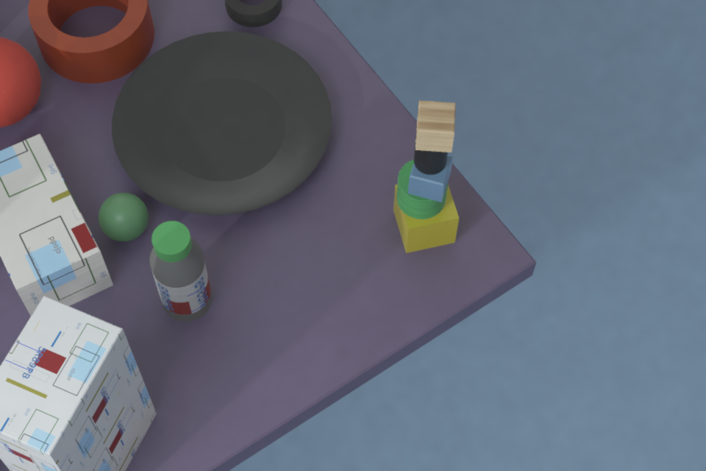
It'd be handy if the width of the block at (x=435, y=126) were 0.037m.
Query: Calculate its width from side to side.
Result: 0.028m
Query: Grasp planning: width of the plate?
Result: 0.201m
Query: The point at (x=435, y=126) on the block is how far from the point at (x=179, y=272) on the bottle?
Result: 0.233m
